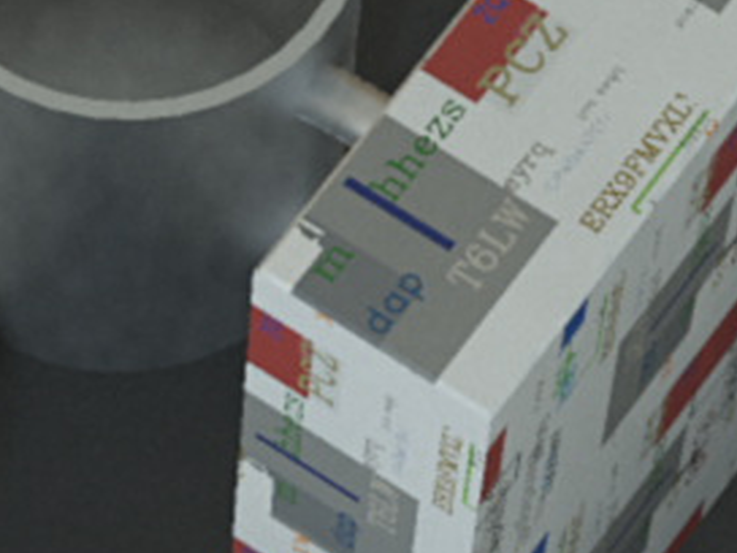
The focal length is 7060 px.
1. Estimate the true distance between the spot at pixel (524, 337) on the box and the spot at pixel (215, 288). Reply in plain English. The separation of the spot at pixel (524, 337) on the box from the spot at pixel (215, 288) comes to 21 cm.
21 cm
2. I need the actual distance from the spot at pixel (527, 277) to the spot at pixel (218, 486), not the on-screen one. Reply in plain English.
Straight line: 22 cm.
